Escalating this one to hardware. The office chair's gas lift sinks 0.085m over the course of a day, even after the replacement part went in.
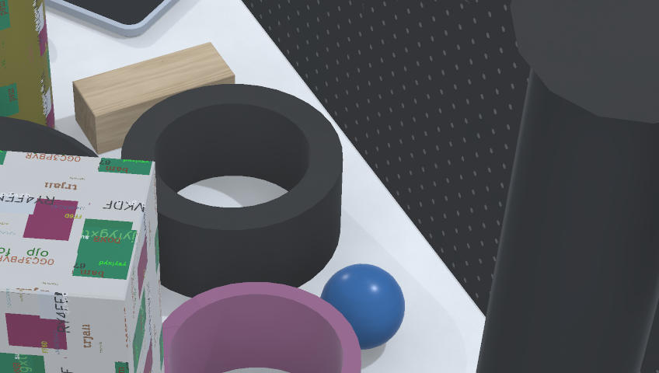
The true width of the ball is 0.038m.
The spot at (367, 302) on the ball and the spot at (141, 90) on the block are 0.196m apart.
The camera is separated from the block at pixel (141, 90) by 1.068m.
